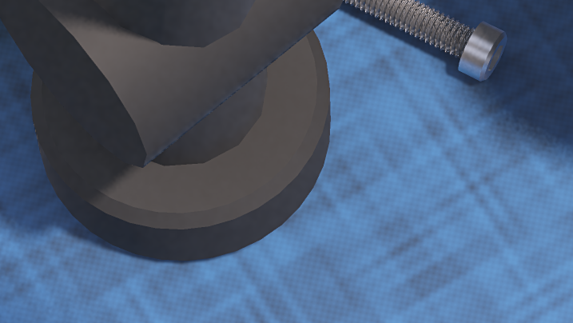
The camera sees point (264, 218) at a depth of 1068mm.
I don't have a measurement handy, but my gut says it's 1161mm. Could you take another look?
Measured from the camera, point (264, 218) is 1068mm away.
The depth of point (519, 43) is 1112mm.
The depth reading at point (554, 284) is 1077mm.
